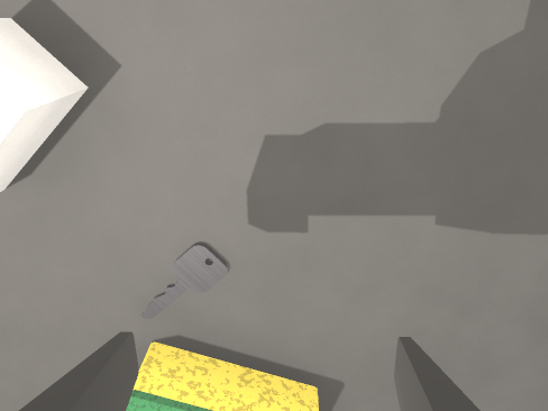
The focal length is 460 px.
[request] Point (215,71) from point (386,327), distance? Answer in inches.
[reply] 6.1in
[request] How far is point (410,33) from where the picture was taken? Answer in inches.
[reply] 7.2in
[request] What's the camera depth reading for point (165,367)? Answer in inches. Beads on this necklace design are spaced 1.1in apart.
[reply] 9.2in
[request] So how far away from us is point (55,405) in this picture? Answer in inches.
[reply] 4.1in
